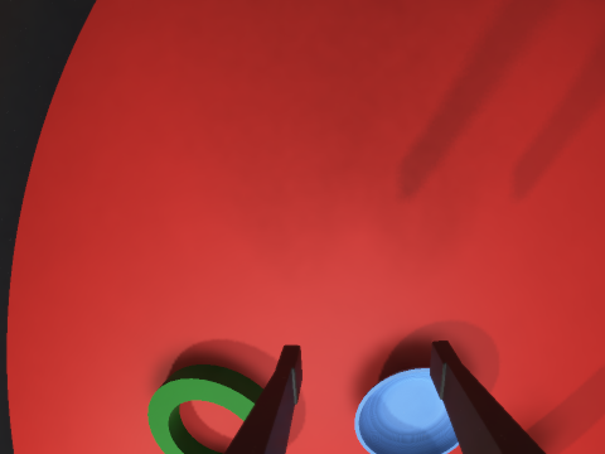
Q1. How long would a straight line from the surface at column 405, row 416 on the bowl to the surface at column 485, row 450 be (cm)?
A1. 18

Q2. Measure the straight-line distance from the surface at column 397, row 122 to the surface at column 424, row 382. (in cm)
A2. 19

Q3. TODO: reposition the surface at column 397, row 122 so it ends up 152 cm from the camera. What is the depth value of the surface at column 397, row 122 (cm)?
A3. 23

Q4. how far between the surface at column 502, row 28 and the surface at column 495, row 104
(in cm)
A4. 6

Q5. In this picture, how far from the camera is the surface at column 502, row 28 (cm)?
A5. 21

